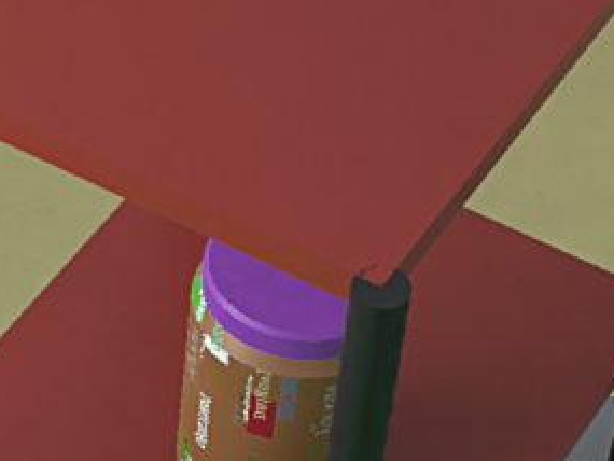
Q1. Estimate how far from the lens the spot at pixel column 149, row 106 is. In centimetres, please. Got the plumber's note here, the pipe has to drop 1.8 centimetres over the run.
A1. approximately 112 cm

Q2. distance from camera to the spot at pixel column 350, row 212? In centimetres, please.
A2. approximately 109.2 cm

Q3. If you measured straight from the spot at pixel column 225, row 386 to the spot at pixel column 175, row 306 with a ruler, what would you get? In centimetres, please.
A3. approximately 15.7 cm

